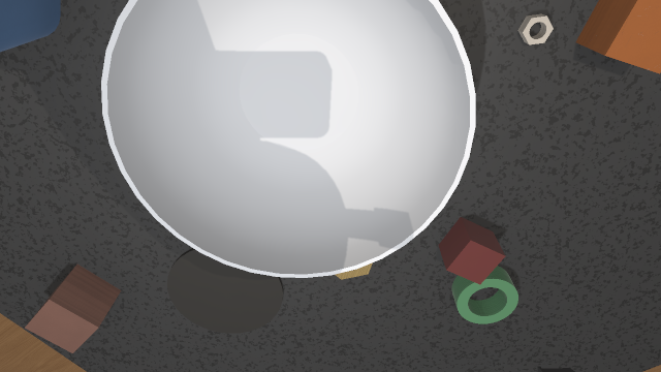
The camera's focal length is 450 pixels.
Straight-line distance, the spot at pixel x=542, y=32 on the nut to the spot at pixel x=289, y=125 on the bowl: 17cm.
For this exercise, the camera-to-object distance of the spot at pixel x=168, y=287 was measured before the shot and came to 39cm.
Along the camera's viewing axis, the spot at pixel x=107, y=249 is 38cm out.
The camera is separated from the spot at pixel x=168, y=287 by 39cm.
